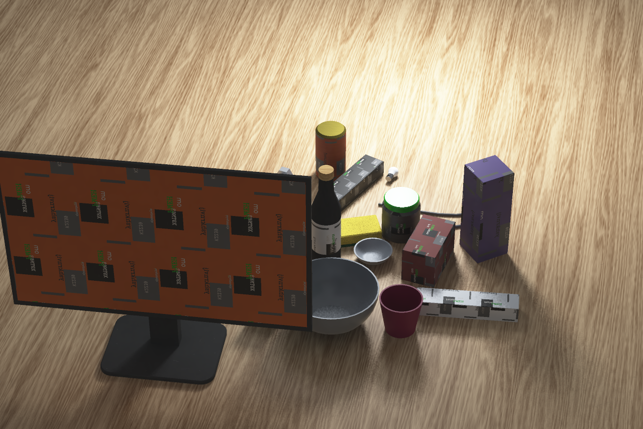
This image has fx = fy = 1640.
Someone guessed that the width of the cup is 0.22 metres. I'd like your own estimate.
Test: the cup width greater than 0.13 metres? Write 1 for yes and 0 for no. 0
